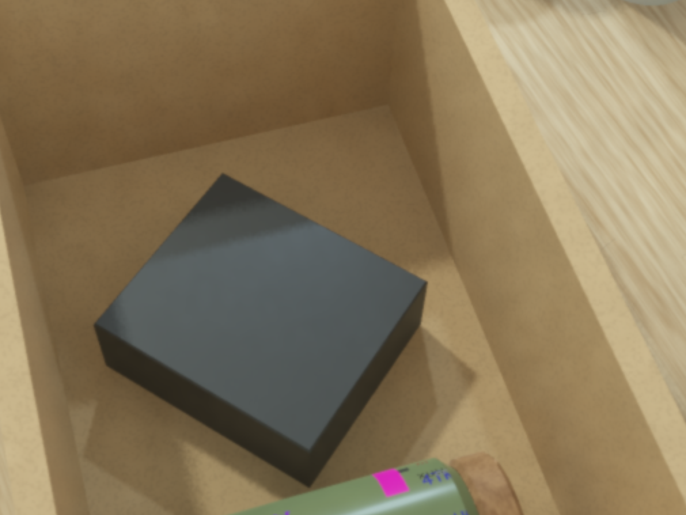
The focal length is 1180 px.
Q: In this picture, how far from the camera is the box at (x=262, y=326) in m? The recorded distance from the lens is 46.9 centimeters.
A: According to the information above, 0.469 m.
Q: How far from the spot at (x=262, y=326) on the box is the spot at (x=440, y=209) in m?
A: 0.11 m
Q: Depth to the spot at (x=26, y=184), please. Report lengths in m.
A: 0.548 m.
